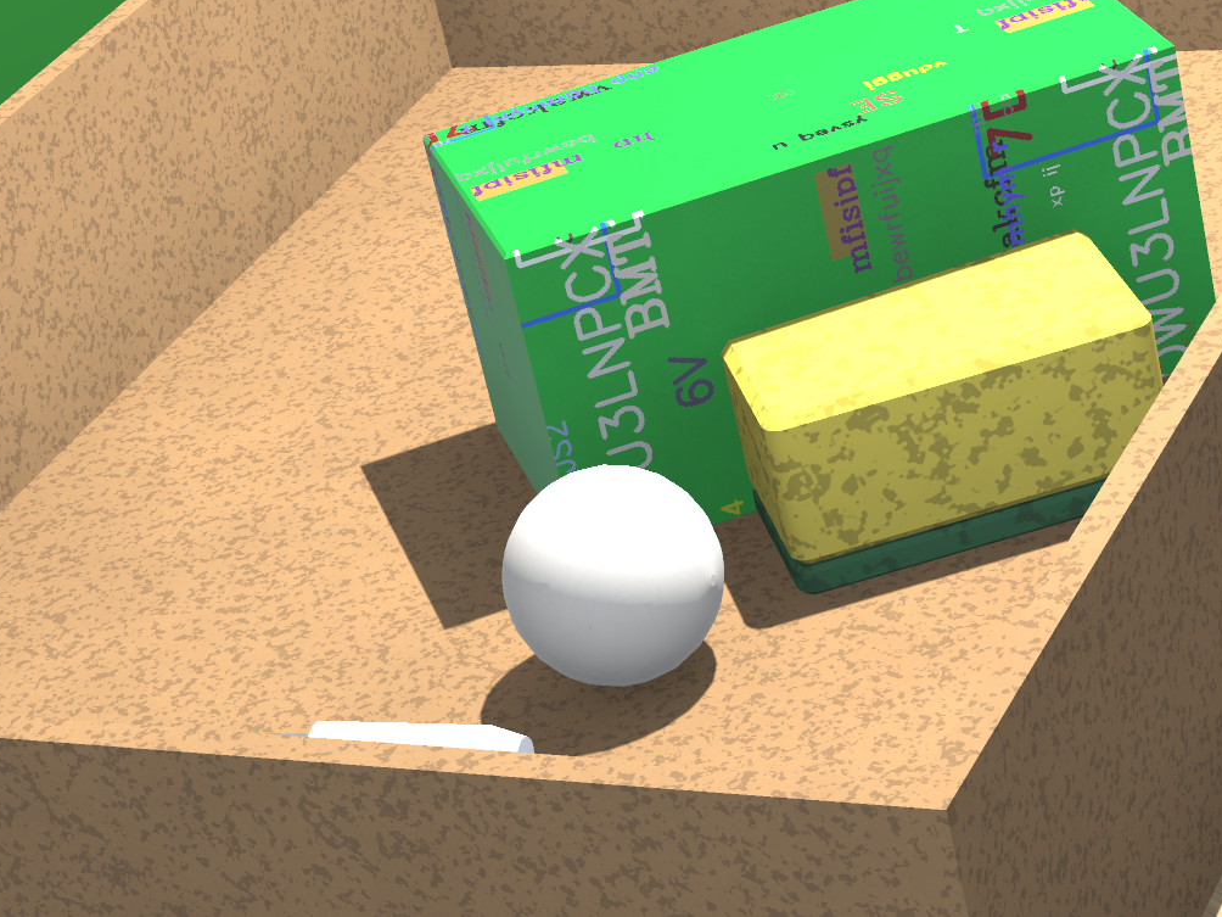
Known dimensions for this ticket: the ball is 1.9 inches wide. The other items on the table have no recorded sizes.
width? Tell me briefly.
1.9 inches wide.
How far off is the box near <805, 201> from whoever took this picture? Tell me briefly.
35.7 inches from the camera.
